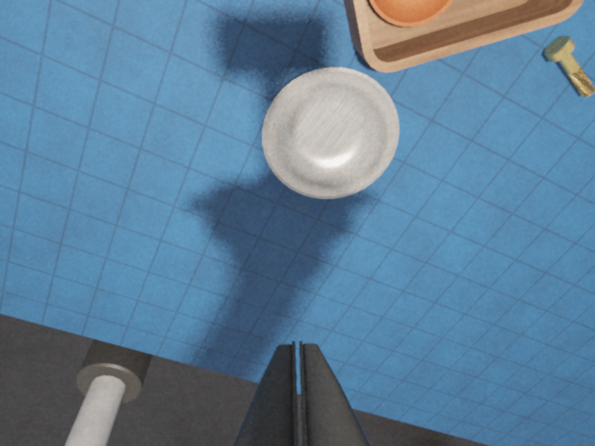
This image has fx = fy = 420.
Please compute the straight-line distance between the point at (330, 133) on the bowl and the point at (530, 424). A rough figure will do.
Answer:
roughly 65cm
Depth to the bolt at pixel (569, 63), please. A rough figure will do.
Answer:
roughly 38cm
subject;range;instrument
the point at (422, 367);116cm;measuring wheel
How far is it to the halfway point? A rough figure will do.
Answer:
58cm
